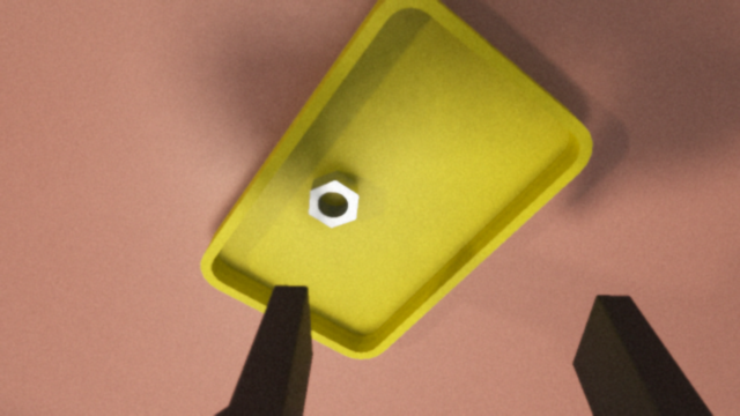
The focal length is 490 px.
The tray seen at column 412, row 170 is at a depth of 13.6 cm.
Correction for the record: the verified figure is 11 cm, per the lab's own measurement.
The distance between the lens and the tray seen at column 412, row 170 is 11 cm.
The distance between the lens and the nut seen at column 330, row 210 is 11.3 cm.
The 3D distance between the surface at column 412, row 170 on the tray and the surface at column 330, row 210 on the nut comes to 2.1 cm.
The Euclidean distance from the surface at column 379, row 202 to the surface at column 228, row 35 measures 4.8 cm.
